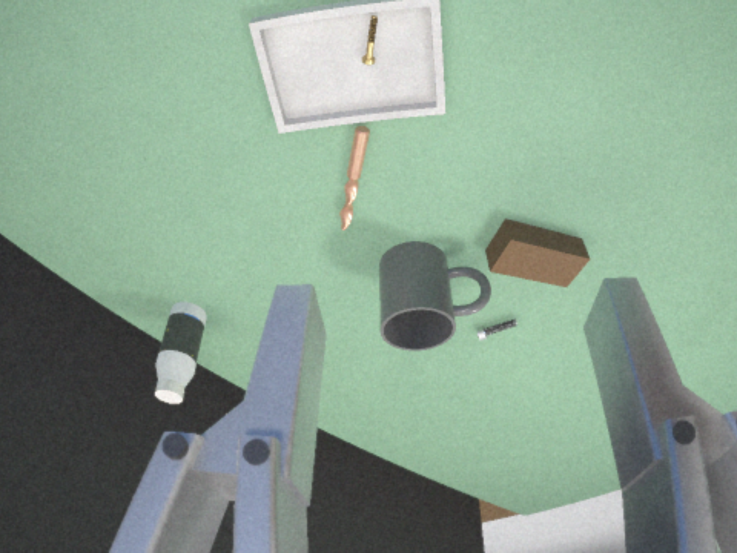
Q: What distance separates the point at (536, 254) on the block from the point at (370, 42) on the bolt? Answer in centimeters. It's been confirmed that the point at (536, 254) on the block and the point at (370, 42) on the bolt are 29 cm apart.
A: 29
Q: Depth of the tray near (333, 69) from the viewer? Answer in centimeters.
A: 39
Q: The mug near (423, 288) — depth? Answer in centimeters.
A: 50.5
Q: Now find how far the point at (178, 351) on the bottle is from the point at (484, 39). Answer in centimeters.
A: 49.7
